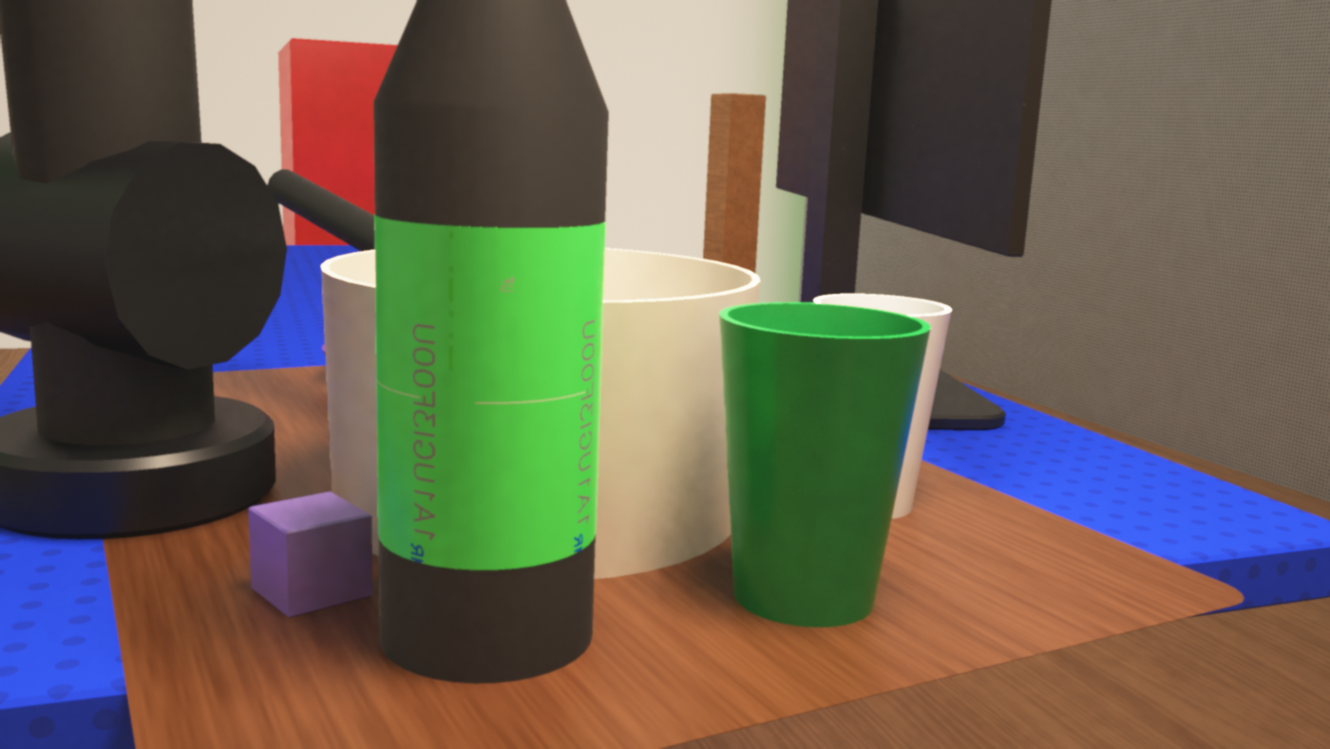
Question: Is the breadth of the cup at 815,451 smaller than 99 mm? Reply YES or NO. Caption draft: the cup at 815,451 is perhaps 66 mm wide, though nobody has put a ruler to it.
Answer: YES

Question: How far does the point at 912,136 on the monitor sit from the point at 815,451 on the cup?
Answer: 329 mm

